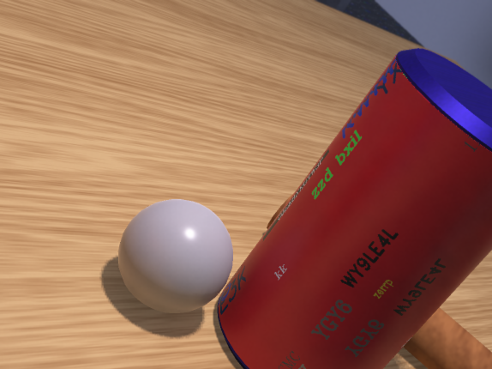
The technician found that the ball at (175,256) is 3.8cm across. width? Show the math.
Physical size ≈ 3.8 cm (your figure)
There's nothing to calculate: the width is 3.8 cm.
